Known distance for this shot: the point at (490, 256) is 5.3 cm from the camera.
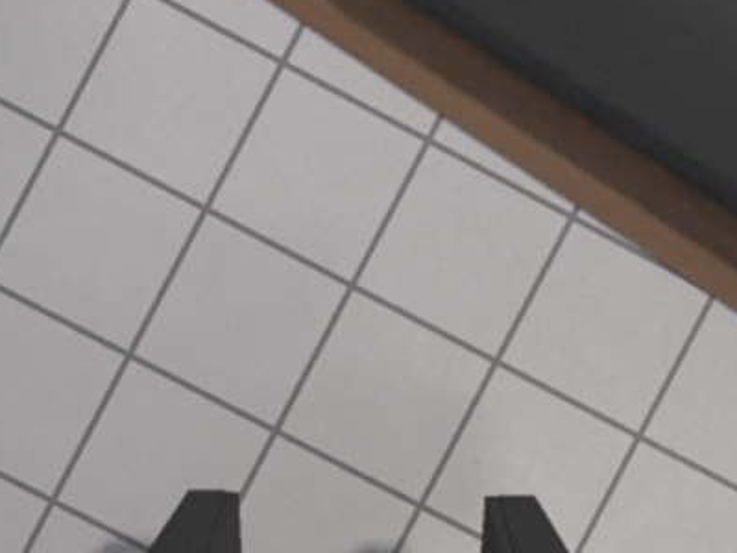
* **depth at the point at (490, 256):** 5.3 cm.
